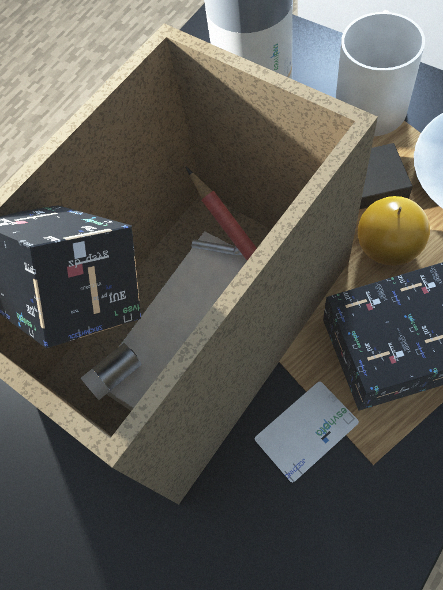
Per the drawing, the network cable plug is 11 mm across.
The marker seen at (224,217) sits 544 mm from the camera.
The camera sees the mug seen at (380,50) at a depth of 665 mm.
